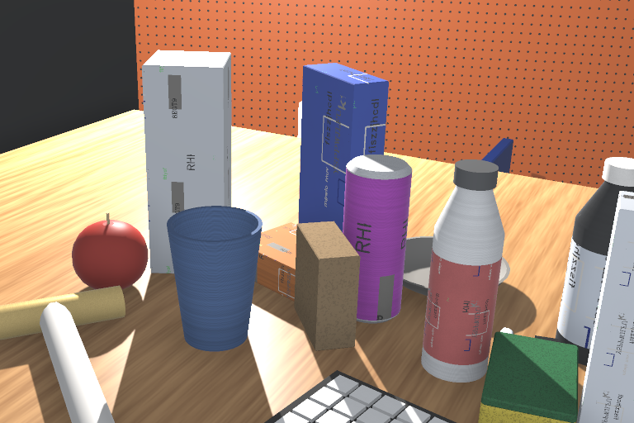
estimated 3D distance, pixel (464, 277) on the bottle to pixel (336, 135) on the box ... 228 millimetres.
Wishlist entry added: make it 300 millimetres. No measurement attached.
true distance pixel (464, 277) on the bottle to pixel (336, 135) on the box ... 228 millimetres.
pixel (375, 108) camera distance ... 721 millimetres.
